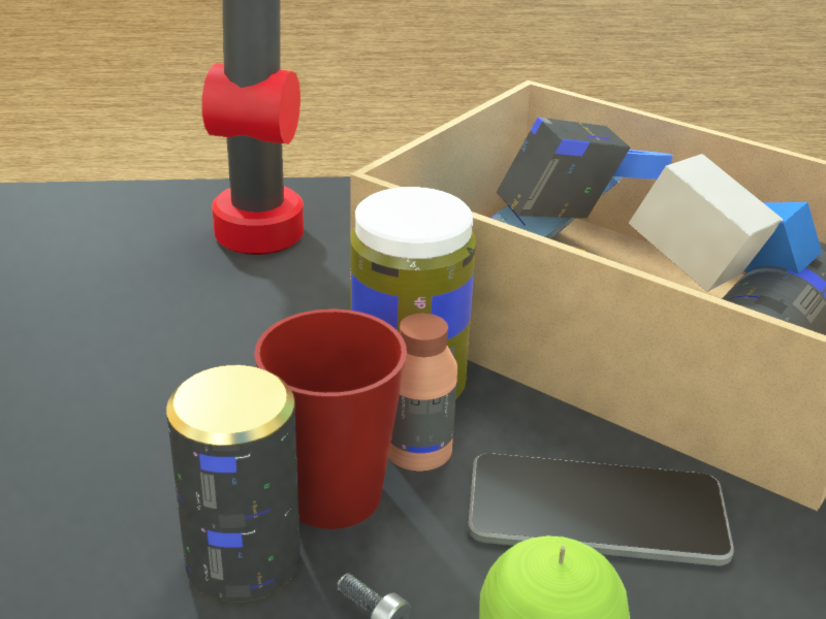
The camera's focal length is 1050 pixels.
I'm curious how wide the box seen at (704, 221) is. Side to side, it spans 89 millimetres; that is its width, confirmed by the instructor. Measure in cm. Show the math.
Real span = 8.9 cm (your figure)
No estimate is needed, so the answer is 8.9 cm.
